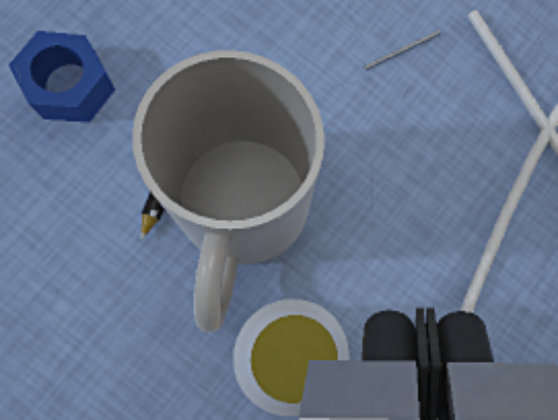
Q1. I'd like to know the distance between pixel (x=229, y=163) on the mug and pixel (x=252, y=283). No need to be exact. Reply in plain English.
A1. Around 0.06 m.

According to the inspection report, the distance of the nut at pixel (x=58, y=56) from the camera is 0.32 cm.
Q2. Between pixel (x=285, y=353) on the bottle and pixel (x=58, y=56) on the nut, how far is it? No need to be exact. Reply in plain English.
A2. Around 0.21 m, point to point.

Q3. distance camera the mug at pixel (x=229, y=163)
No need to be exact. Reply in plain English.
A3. 0.32 m from the camera.

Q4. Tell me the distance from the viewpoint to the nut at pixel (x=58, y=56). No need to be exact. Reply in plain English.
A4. Roughly 0.32 m. The 0.32 cm figure must have the wrong number or unit.

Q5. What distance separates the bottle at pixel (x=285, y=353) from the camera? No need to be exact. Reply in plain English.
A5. The camera is 0.2 m from the bottle at pixel (x=285, y=353).

